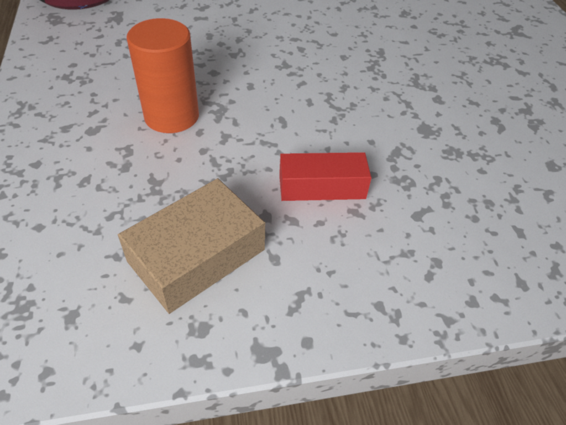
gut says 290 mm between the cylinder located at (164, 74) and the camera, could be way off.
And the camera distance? 308 mm
